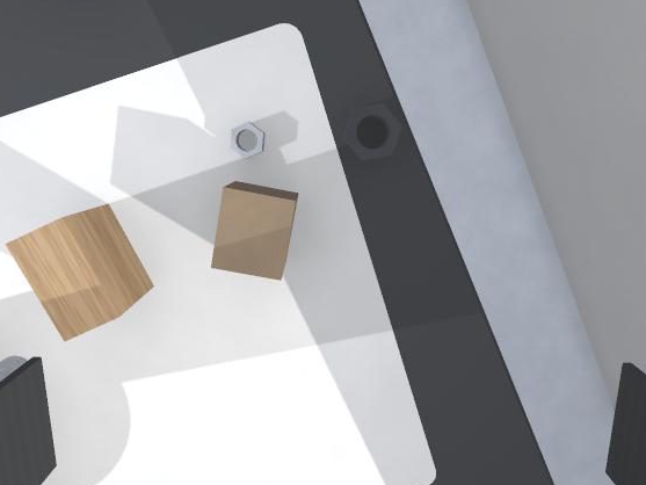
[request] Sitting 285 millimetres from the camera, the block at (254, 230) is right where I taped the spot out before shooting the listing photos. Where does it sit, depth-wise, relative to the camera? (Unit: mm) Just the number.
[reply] 285
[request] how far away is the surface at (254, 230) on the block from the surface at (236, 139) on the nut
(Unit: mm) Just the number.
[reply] 66
